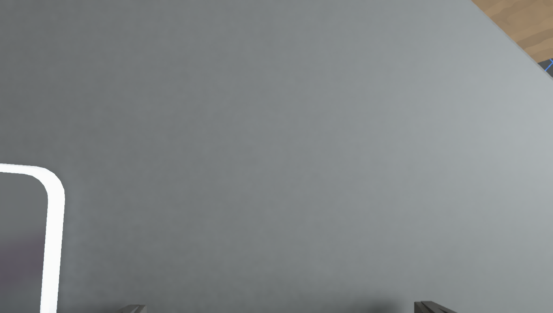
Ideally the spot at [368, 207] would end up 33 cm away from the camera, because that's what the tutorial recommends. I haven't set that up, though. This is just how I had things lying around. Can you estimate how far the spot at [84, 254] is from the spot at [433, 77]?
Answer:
~13.9 cm.
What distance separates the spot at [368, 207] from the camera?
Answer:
~14.6 cm.
